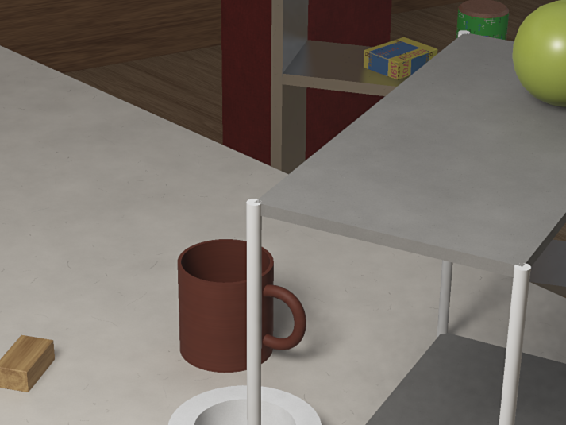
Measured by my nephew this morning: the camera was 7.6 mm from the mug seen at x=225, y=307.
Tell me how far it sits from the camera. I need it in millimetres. About 1189 mm, going by the photo. Is 7.6 mm a typo?
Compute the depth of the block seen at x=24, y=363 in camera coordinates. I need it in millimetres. 1184 mm
